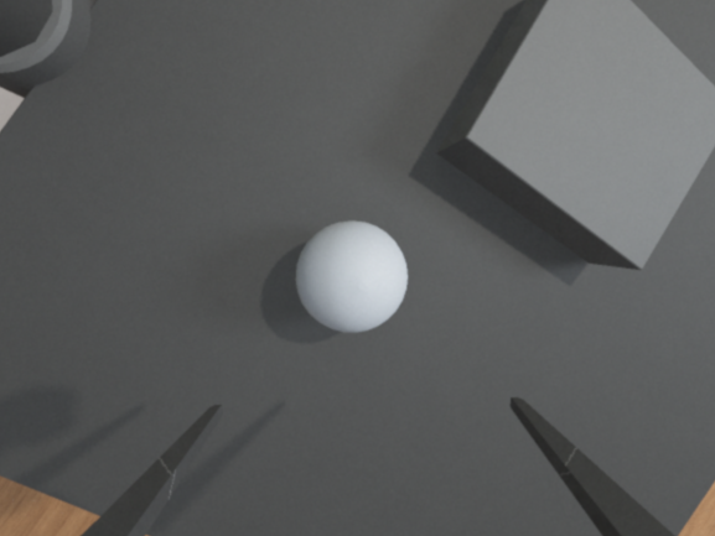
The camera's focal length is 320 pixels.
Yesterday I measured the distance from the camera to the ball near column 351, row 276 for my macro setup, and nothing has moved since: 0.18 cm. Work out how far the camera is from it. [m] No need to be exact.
0.18 cm can't be right. It looks like about 0.18 metres.
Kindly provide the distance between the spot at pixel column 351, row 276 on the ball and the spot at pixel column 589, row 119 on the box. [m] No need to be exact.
roughly 0.2 metres
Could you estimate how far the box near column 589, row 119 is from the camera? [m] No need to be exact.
roughly 0.22 metres
